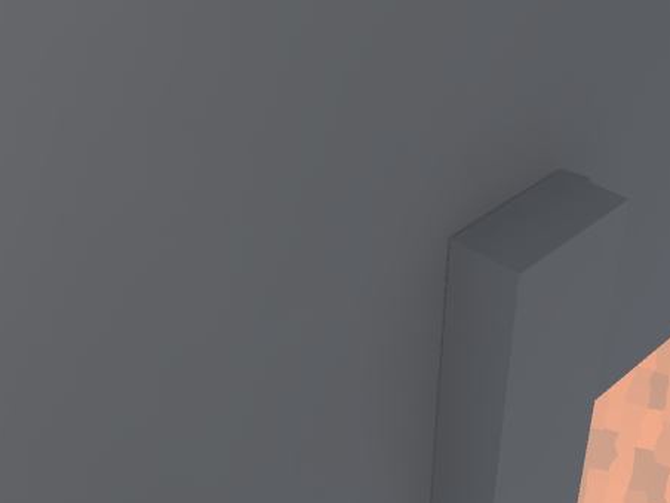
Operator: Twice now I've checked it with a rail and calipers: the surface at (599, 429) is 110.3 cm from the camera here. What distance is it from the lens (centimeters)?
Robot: It's 110.3 cm away.
